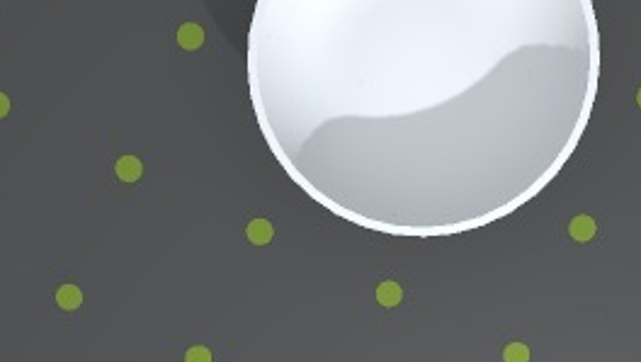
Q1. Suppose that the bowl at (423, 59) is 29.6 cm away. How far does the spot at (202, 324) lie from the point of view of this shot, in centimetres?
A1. 30.6 centimetres from the camera.

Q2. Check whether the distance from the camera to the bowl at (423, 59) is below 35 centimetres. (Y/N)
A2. Y.

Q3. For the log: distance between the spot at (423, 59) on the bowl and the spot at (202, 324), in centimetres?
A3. I get 9.9 centimetres.

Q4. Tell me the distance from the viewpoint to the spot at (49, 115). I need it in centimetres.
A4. The camera is 30.1 centimetres from the spot at (49, 115).

